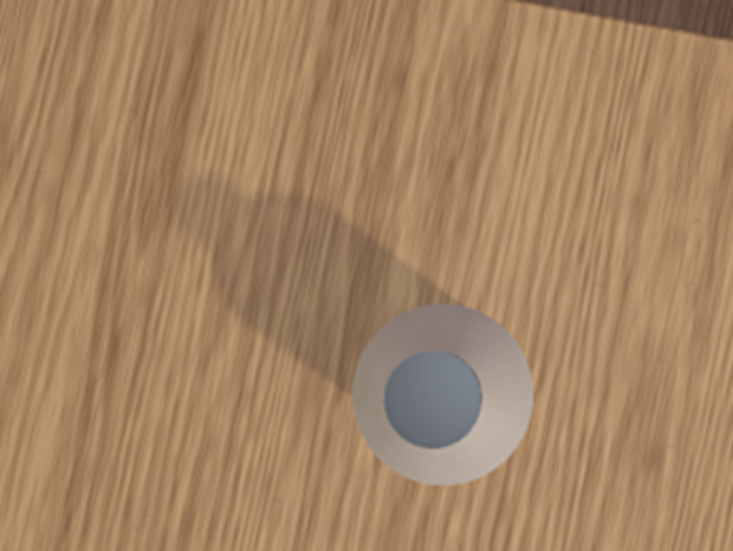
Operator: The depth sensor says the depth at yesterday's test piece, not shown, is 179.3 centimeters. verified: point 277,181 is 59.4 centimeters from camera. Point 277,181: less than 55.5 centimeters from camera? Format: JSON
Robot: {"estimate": false}
